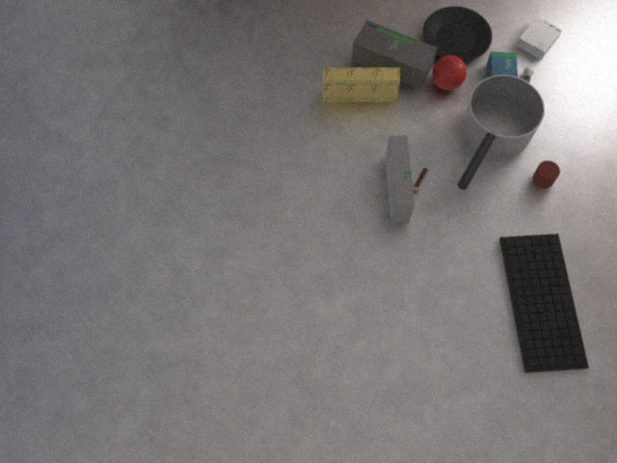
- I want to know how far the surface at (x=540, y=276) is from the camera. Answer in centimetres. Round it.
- 155 cm.
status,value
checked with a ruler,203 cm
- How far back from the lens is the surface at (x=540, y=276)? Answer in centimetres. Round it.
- 203 cm.
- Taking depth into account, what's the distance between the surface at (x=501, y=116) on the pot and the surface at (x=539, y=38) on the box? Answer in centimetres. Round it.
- 32 cm.
